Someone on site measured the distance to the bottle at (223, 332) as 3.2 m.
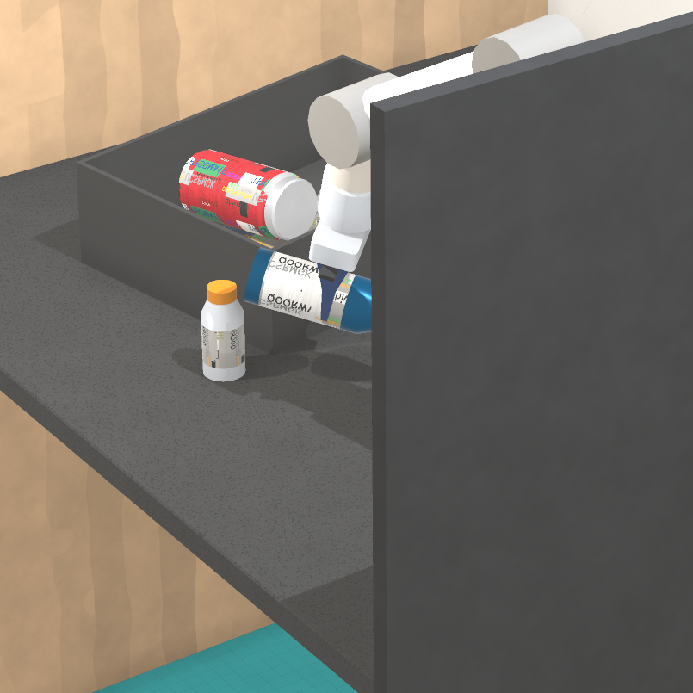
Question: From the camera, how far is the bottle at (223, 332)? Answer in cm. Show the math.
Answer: Distance from the camera = 320.0 cm, as given
Answer: 320.0 cm
